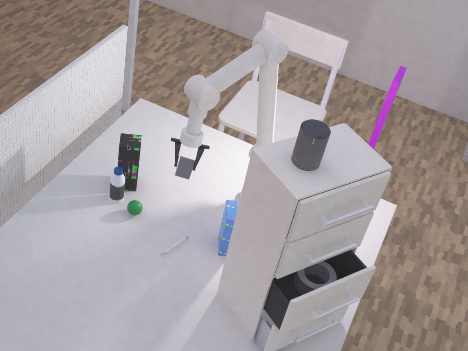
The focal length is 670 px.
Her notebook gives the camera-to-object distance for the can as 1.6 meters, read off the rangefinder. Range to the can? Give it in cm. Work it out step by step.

Depth = 160.0 cm, as given
There's nothing to calculate: the depth is 160.0 cm.
